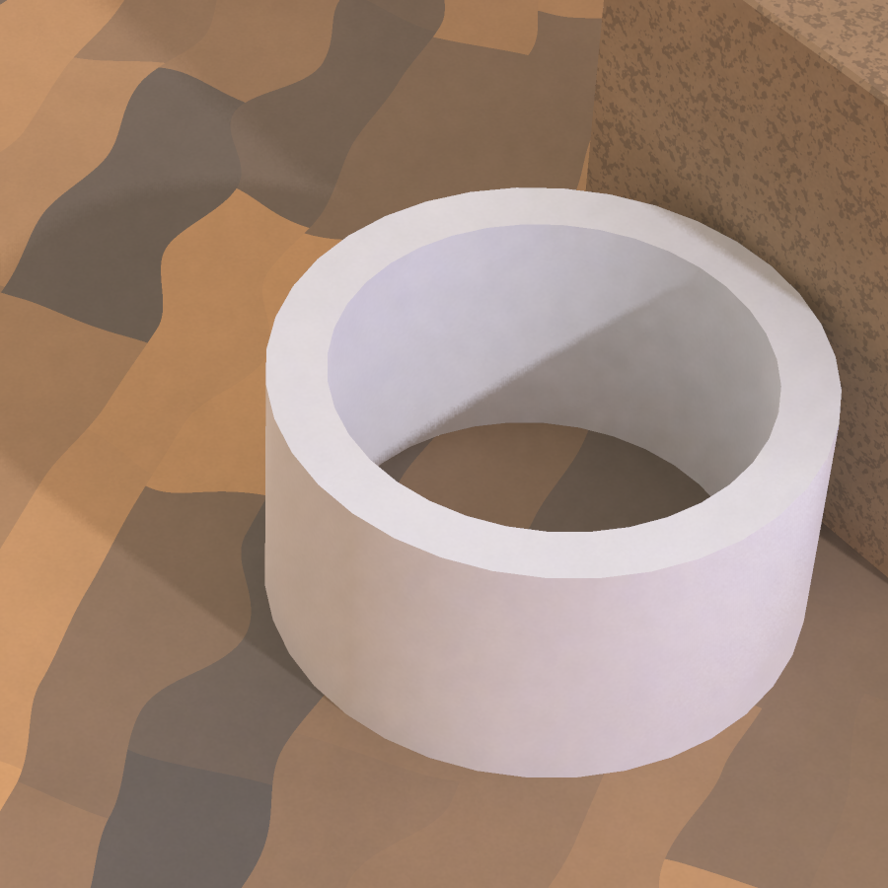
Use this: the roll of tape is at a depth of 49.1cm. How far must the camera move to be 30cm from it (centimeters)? 19.1cm
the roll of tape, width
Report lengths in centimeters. approx. 9.3cm
